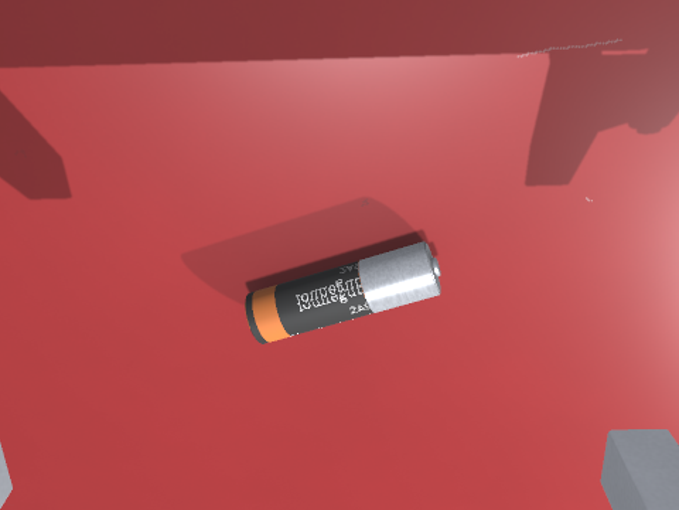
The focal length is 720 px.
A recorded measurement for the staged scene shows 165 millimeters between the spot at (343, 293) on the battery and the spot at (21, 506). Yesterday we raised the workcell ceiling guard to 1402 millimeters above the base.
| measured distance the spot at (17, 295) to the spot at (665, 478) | 174 millimeters. |
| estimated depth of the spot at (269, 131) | 176 millimeters. |
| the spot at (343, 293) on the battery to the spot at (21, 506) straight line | 165 millimeters. |
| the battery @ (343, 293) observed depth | 191 millimeters. |
